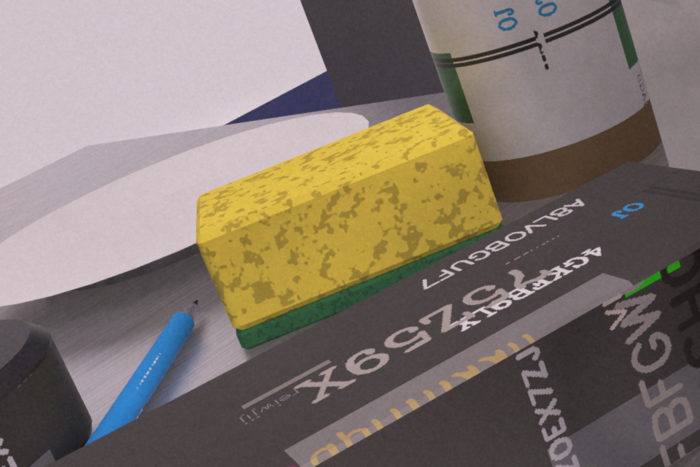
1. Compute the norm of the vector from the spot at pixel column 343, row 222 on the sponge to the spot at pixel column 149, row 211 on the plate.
236 mm
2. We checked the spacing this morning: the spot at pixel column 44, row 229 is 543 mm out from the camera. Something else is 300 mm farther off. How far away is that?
843 mm
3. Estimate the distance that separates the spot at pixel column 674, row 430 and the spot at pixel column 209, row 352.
171 mm
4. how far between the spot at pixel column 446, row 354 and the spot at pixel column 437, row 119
165 mm
